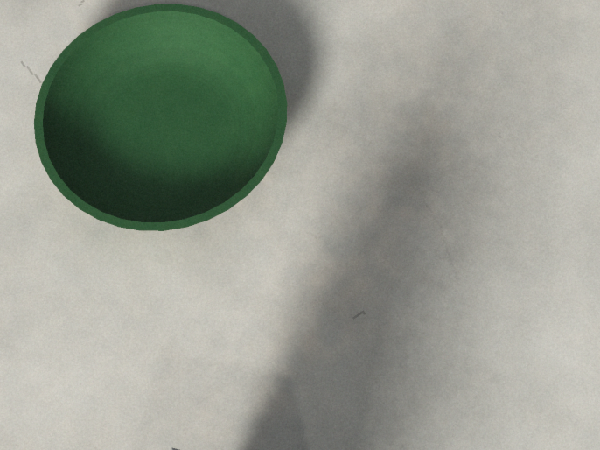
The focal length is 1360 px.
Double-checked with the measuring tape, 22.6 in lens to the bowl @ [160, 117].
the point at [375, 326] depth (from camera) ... 21.3 in.
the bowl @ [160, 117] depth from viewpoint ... 22.6 in.
